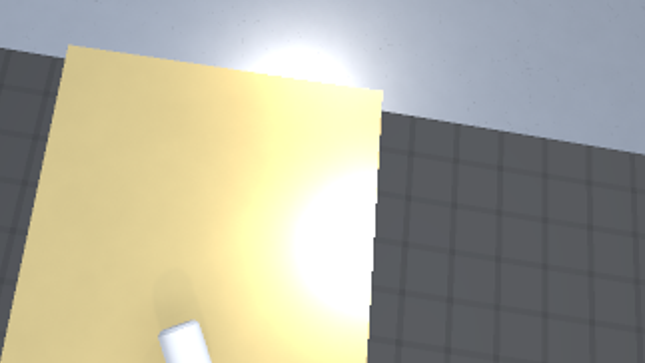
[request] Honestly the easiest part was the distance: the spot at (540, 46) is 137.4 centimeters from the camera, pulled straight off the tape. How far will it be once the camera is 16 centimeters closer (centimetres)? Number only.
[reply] 121.4
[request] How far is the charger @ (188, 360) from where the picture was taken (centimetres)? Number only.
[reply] 30.9
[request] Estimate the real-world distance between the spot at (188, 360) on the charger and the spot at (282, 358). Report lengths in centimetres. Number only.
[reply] 7.5
